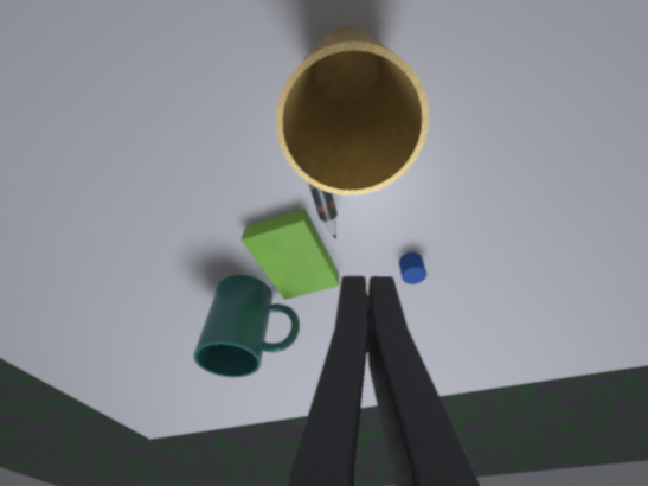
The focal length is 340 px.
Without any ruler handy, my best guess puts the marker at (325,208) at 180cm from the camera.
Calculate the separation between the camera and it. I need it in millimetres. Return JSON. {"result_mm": 308}
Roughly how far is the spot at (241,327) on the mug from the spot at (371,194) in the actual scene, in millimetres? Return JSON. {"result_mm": 183}
